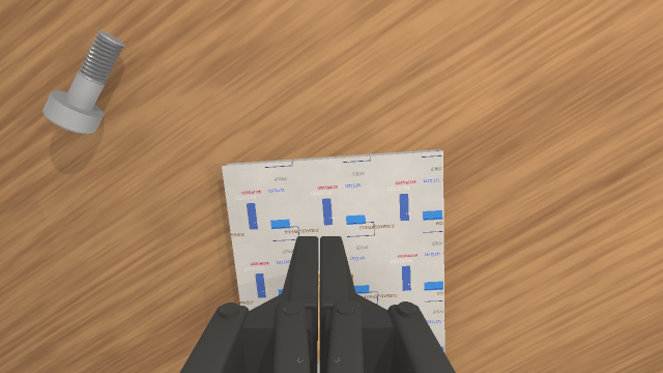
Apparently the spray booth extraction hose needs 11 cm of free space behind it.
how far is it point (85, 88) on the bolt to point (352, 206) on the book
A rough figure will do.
19 cm
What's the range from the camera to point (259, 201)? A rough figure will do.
25 cm
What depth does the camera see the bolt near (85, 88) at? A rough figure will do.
23 cm
